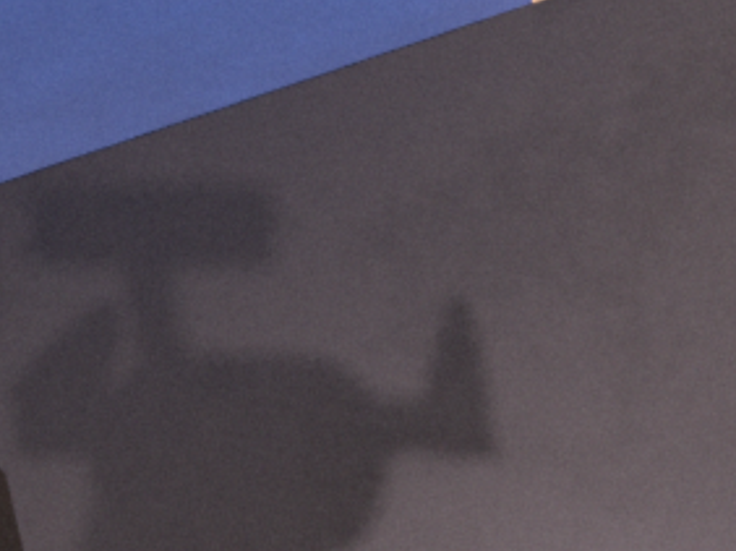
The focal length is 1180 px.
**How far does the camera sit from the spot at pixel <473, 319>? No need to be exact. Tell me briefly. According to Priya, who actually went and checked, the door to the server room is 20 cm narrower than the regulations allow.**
Looks like 46 cm.

